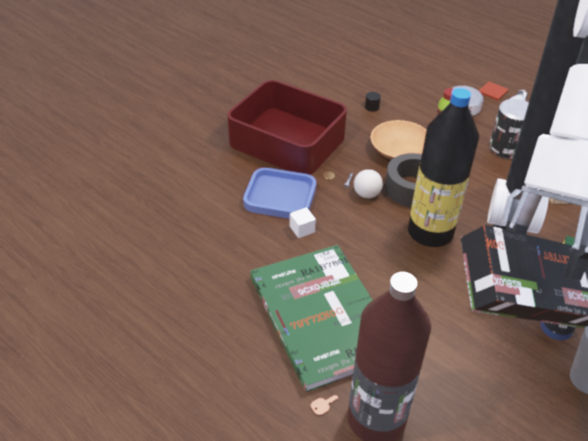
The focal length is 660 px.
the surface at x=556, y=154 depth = 0.72 meters.
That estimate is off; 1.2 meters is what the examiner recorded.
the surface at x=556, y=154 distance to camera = 1.2 meters.
